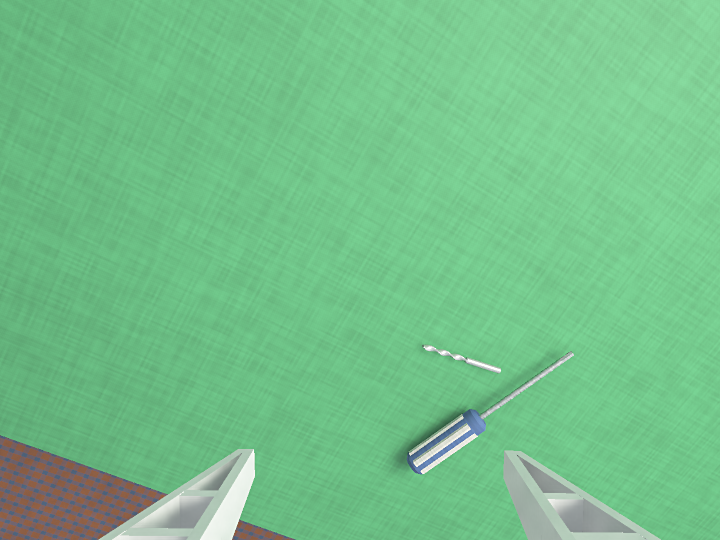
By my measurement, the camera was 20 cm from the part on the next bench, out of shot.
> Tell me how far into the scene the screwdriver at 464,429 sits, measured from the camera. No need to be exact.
Approx. 41 cm.
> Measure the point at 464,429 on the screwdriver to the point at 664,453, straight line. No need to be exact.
Approx. 19 cm.
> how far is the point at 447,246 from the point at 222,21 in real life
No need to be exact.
Approx. 20 cm.
